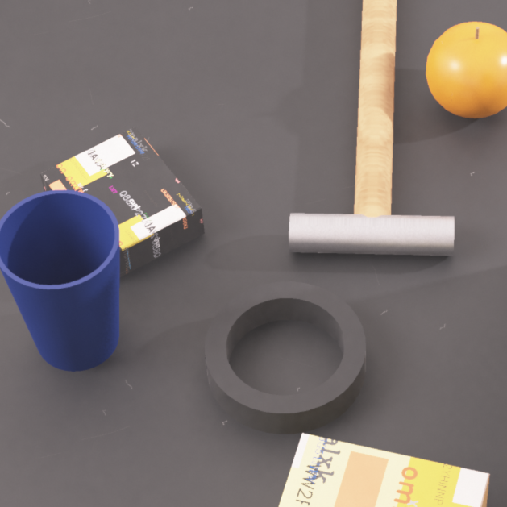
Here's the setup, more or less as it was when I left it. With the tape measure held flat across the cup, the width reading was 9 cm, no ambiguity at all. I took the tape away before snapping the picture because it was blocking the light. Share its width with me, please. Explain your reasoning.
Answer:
Real span = 9.0 cm (your figure)
So the width is 9.0 cm.
